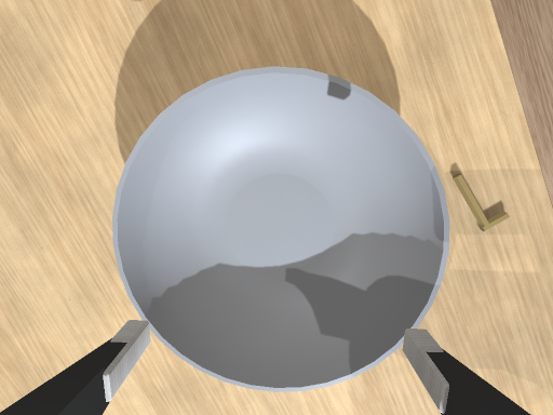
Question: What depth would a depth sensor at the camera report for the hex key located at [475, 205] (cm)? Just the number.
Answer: 18.5

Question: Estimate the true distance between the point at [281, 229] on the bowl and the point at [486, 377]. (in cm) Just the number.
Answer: 19.7

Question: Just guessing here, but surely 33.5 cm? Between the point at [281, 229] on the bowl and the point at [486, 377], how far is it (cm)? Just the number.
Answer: 19.7

